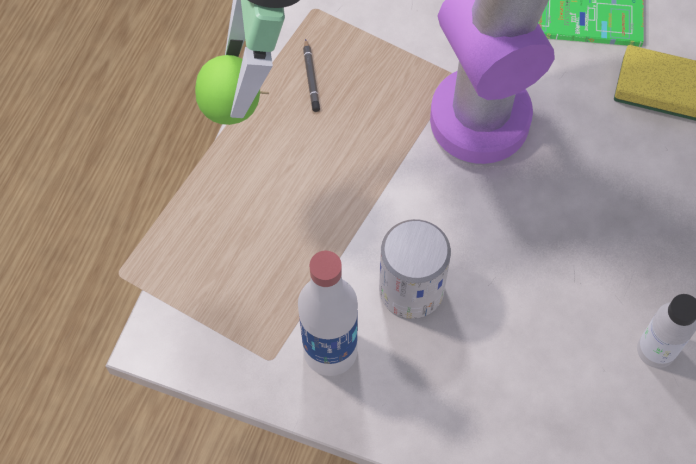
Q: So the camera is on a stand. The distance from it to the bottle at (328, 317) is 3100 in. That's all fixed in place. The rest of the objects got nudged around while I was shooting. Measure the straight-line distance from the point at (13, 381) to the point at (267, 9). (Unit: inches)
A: Roughly 55.2 in
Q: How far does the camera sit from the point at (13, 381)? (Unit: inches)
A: Roughly 85.6 in
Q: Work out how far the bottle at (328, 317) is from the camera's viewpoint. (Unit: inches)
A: That 3100 in doesn't fit this picture. I'd estimate 44 in.
